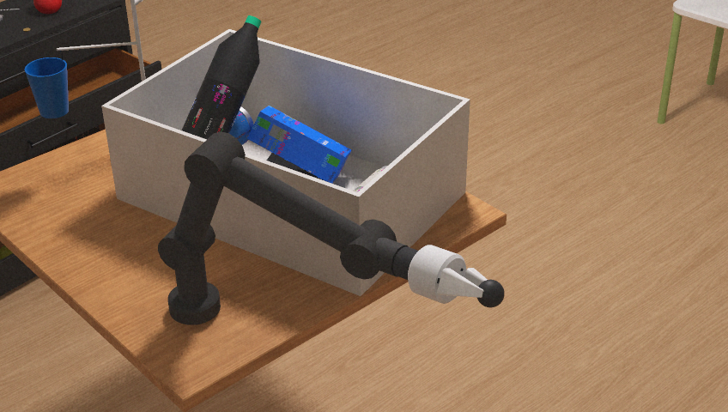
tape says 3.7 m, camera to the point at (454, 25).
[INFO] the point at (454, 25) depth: 3.7 m
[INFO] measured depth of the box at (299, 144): 1.8 m
